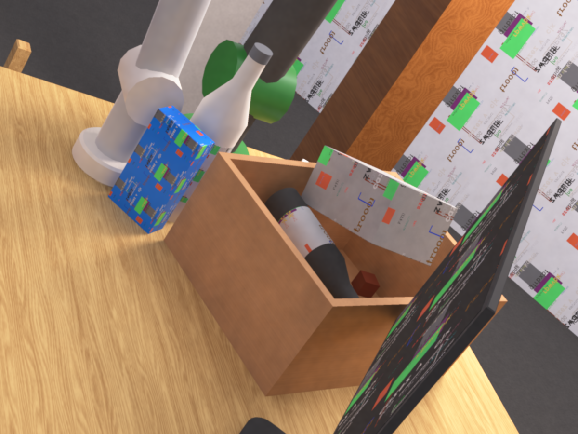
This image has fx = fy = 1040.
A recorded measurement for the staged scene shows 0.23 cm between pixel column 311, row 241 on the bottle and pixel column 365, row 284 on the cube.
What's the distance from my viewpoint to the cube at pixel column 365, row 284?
1.7 m
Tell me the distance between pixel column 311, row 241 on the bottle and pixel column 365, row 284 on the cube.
It looks closer to 0.23 m, so I'd double-check that 0.23 cm.
